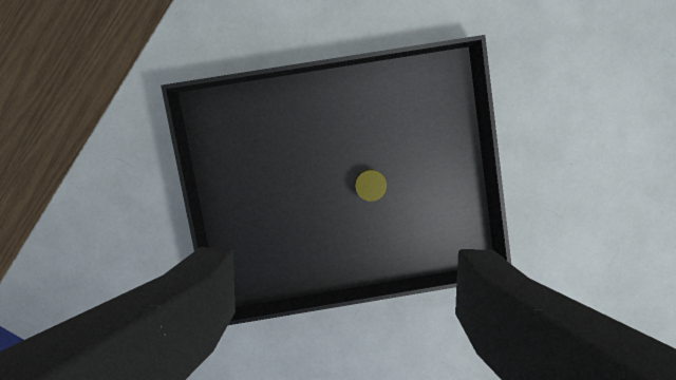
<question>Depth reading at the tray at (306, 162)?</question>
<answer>45.5 centimeters</answer>
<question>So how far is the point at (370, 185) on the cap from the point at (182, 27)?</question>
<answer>22.9 centimeters</answer>
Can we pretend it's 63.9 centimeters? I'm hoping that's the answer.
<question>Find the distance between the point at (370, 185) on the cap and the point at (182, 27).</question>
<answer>22.9 centimeters</answer>
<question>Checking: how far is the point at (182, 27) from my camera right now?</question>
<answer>43.9 centimeters</answer>
